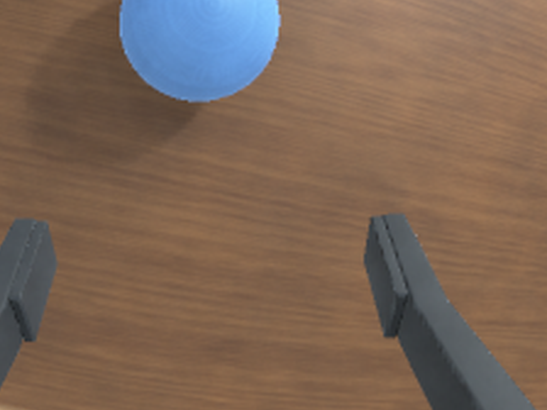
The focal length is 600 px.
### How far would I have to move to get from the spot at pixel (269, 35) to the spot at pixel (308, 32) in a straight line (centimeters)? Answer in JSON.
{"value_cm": 7}

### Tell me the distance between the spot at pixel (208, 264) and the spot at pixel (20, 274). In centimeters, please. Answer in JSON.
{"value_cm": 19.8}

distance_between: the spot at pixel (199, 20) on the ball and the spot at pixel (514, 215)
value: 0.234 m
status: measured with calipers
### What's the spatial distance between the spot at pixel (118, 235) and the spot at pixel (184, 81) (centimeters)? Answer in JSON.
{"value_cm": 9.1}

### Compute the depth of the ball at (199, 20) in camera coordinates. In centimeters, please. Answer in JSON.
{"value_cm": 21.4}

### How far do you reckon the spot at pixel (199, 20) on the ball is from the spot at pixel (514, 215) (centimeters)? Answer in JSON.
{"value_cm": 23.4}

